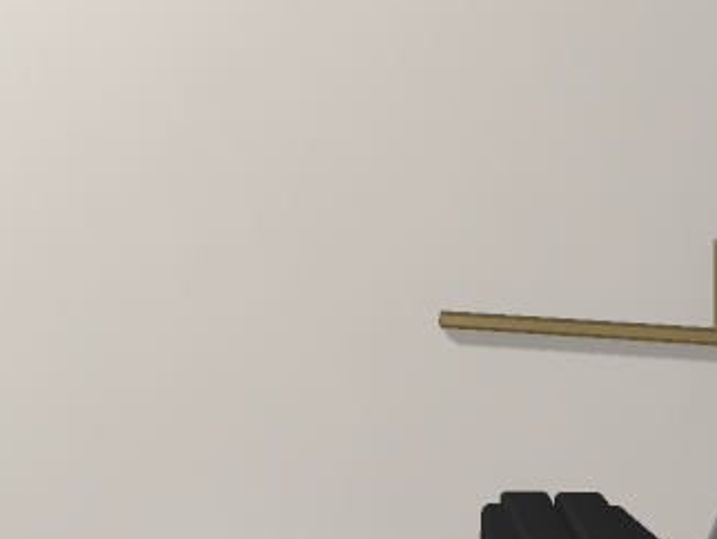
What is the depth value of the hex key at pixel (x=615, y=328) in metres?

around 0.171 m

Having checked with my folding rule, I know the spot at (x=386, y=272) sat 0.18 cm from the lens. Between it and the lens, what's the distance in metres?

That 0.18 cm doesn't fit this picture. I'd estimate 0.176 m.

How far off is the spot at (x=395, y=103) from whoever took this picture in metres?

around 0.176 m

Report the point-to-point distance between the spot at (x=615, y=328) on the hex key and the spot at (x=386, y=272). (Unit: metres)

around 0.055 m

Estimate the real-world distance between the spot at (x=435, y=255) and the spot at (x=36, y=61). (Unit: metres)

around 0.116 m

